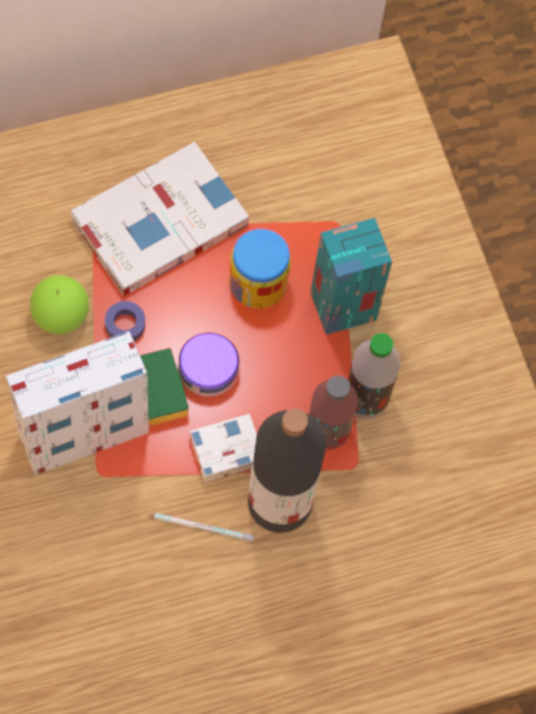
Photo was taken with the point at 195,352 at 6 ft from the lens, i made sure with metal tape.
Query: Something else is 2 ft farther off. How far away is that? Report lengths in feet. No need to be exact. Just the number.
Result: 8
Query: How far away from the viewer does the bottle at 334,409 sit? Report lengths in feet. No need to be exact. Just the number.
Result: 6
